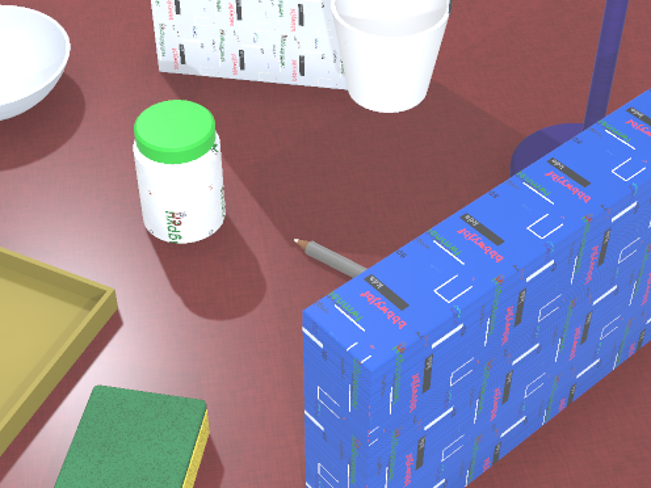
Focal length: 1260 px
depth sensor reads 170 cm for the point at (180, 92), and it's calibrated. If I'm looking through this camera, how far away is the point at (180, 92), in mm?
1700
